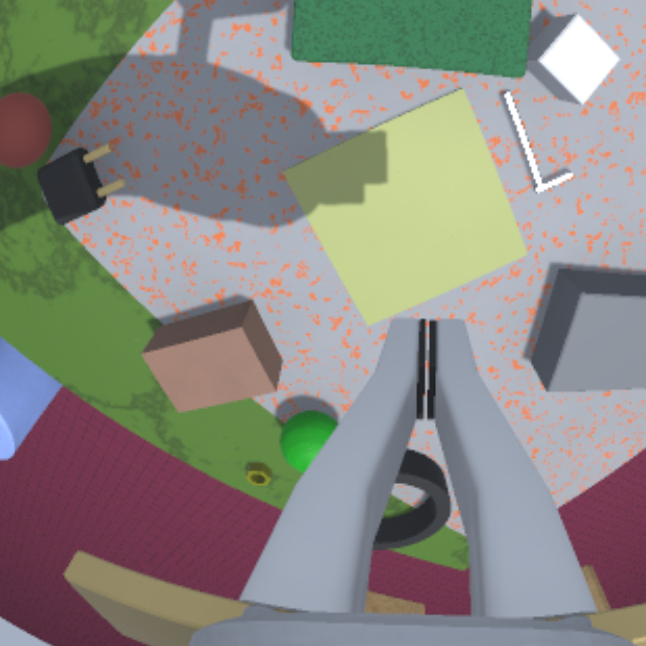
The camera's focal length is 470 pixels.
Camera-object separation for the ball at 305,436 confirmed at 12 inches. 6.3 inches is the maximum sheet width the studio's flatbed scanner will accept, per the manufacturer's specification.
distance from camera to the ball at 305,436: 12 inches
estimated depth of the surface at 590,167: 9.3 inches
